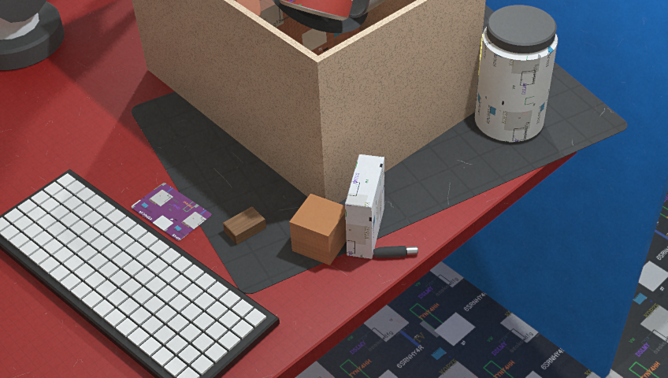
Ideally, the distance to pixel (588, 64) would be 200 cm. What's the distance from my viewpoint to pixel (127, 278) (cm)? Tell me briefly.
Pixel (127, 278) has a depth from the camera of 100.7 cm.
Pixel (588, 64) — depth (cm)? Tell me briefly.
In camera coordinates, pixel (588, 64) has a depth of 147.9 cm.
